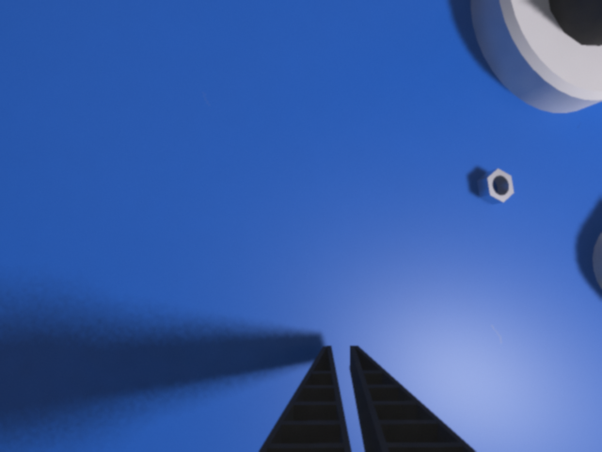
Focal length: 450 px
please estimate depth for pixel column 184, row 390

Roughly 15.1 centimeters.

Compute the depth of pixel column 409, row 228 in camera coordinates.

Roughly 18.5 centimeters.

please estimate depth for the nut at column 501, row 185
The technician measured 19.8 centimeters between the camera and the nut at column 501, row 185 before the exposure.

19.8 centimeters.

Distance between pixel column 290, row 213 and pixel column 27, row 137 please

Roughly 9 centimeters.

